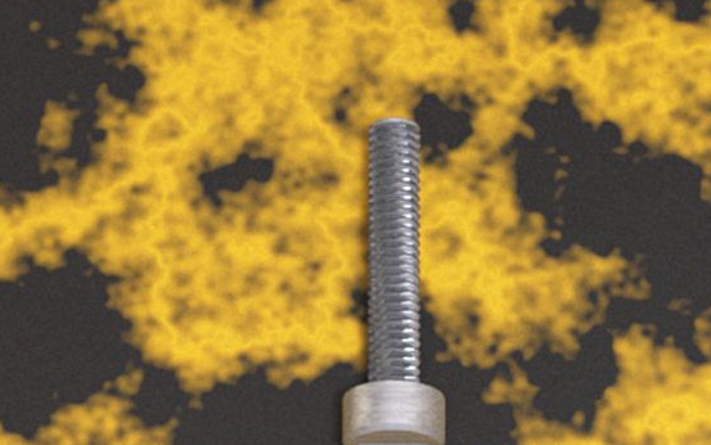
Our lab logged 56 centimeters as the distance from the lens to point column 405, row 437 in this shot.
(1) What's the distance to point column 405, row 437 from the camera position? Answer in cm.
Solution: 56 centimeters
